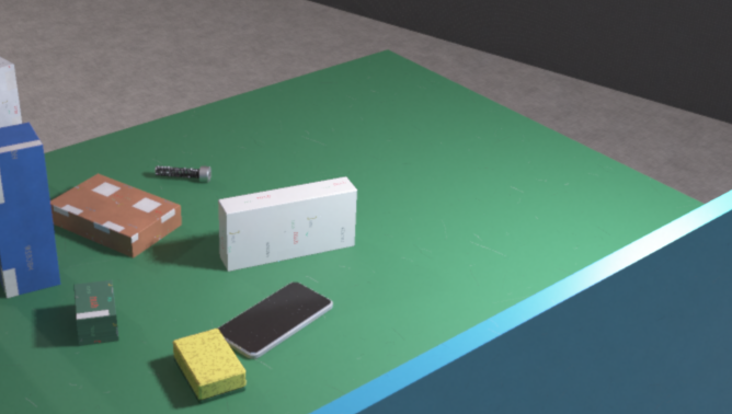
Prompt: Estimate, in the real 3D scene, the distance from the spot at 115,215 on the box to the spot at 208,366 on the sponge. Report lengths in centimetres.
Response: Roughly 35 centimetres.

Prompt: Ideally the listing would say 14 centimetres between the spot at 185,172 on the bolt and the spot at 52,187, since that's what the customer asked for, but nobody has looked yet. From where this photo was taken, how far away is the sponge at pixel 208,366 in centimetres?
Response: Roughly 119.6 centimetres.

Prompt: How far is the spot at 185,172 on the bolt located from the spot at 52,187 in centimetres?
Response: Roughly 20.1 centimetres.

